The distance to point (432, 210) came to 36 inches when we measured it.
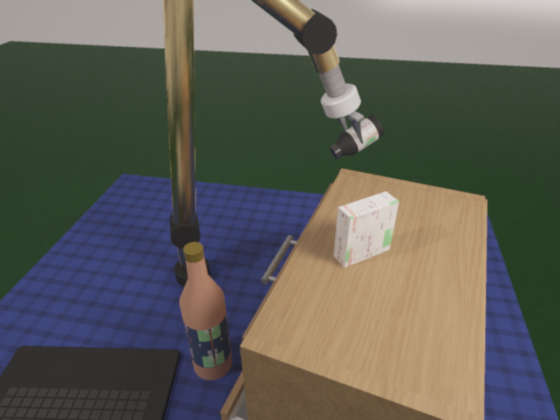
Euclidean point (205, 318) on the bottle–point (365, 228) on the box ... 17.3 inches
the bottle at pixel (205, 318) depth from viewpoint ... 37.2 inches
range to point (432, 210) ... 36 inches
